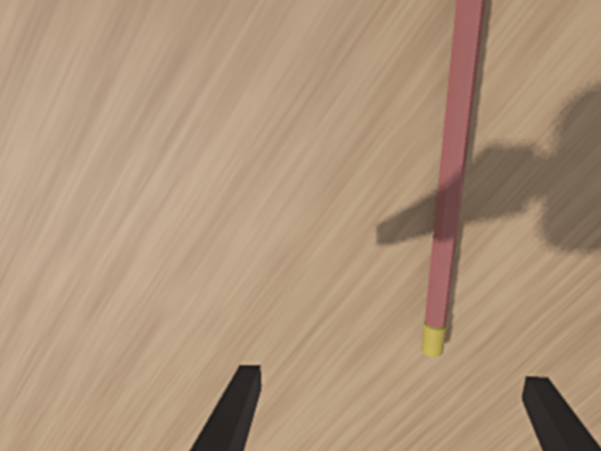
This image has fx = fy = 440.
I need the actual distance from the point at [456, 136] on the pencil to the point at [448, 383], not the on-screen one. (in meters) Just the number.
0.11
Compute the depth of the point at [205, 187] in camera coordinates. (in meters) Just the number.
0.161
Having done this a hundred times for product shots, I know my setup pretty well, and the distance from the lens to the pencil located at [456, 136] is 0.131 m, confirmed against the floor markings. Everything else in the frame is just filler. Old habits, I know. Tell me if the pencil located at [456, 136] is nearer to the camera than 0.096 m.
nope
